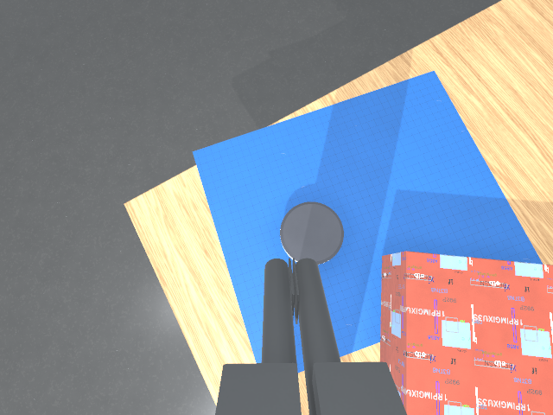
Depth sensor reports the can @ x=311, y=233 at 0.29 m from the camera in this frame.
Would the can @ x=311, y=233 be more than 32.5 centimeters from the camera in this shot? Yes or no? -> no
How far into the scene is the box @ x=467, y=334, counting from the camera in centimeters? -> about 22.8 centimeters
